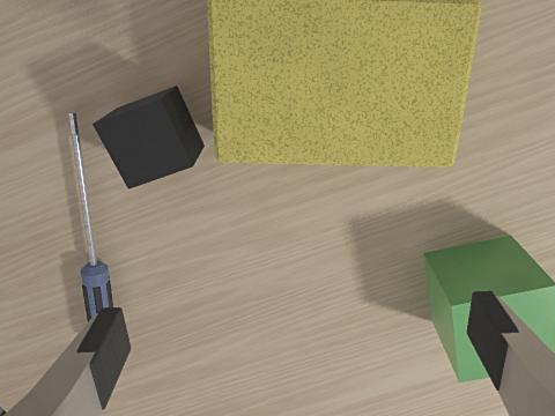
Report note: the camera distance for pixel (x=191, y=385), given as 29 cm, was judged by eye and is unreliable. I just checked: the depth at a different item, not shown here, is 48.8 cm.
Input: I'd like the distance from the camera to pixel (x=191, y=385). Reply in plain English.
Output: The camera is separated from pixel (x=191, y=385) by 29.2 cm.
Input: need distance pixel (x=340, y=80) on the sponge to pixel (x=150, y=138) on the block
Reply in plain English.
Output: In the real scene, pixel (x=340, y=80) on the sponge and pixel (x=150, y=138) on the block are separated by 8.1 cm, point to point.
